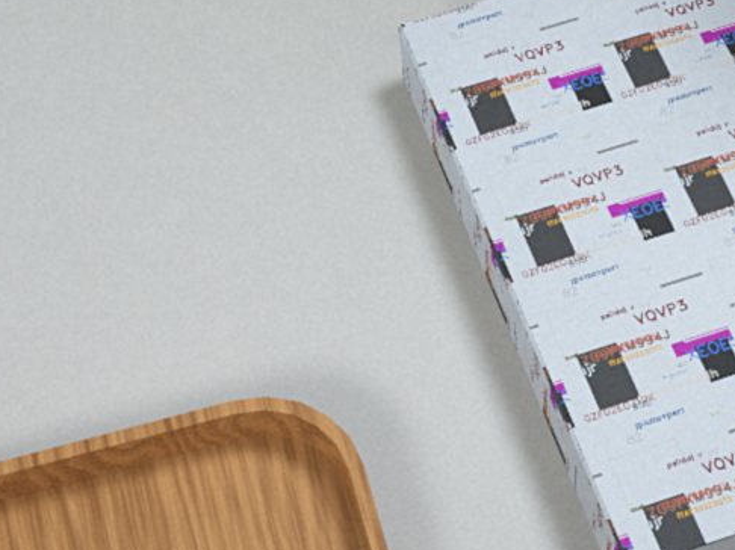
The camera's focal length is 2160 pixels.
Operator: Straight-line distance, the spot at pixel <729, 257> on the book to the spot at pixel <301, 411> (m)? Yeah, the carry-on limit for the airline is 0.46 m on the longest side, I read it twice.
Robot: 0.135 m.
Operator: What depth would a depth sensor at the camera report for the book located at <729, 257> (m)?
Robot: 0.642 m.
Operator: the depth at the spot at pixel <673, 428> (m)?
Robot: 0.613 m.
